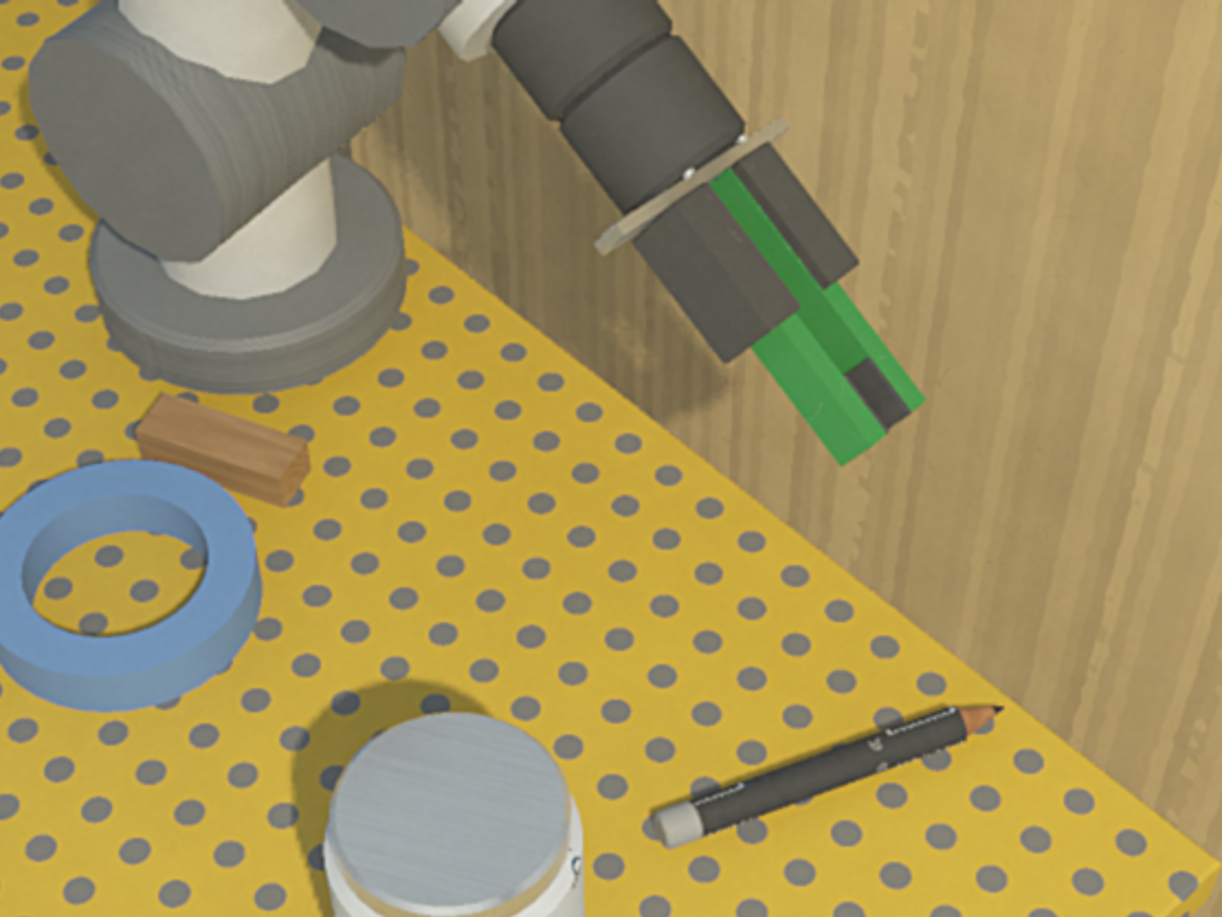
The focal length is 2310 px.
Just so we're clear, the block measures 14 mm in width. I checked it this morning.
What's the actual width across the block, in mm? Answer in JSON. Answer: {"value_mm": 14}
